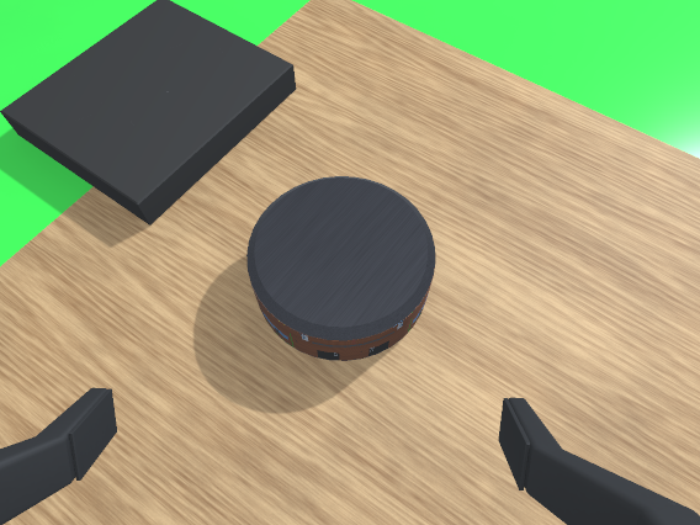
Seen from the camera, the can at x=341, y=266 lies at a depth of 23 centimetres.
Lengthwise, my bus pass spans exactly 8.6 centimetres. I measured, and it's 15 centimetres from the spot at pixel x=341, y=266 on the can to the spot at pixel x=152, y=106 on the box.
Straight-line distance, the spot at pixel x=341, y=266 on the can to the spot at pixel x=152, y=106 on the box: 15 centimetres.
